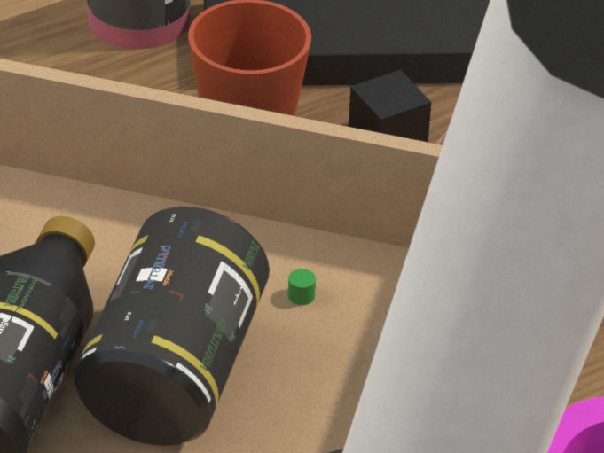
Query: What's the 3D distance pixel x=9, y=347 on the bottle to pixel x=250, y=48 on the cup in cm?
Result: approx. 29.8 centimeters
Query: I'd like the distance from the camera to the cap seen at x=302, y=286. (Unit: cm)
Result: approx. 127.9 centimeters
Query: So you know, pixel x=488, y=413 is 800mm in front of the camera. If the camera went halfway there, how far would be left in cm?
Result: 40 centimeters
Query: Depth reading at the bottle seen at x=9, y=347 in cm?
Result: approx. 117.4 centimeters
